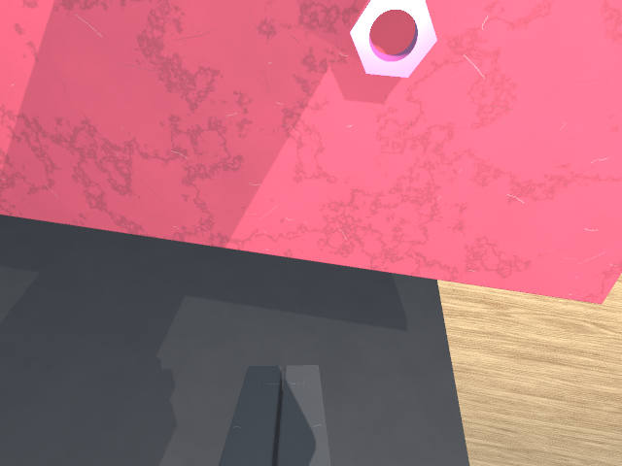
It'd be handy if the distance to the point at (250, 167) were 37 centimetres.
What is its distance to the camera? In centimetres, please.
28.3 centimetres

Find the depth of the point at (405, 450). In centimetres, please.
54.9 centimetres

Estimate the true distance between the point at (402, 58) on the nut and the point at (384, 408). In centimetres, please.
52.5 centimetres

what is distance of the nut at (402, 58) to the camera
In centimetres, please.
21.3 centimetres

